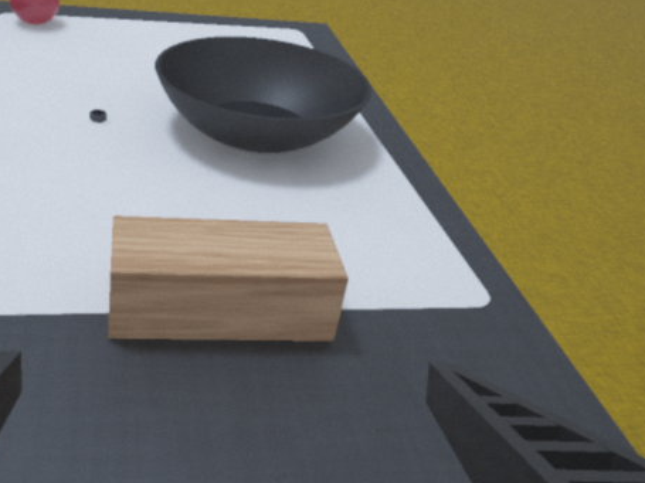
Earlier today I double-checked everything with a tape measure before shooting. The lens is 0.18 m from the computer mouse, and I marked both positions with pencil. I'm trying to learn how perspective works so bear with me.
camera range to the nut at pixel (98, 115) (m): 0.443
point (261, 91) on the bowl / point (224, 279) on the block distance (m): 0.25
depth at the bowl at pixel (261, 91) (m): 0.505
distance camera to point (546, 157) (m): 2.132
